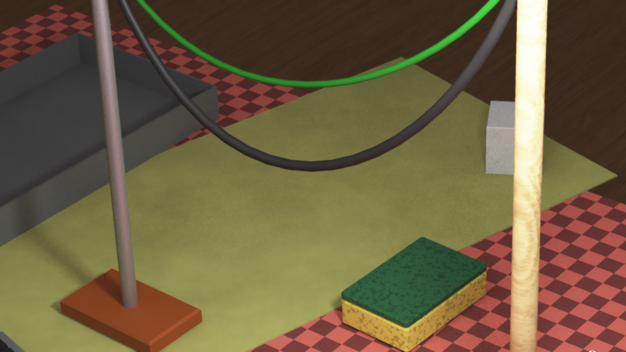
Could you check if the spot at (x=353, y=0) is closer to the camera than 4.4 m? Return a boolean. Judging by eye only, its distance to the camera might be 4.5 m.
true
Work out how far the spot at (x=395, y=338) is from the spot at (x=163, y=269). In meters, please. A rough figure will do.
about 0.2 m
